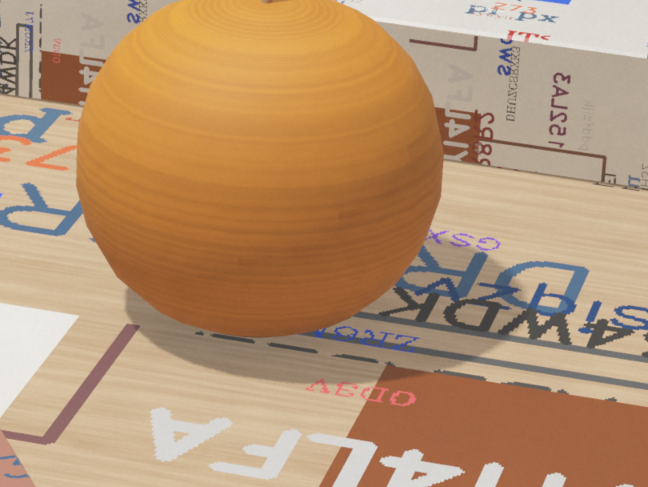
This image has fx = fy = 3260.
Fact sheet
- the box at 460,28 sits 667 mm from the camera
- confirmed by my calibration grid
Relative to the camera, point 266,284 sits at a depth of 571 mm.
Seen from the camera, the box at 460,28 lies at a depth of 667 mm.
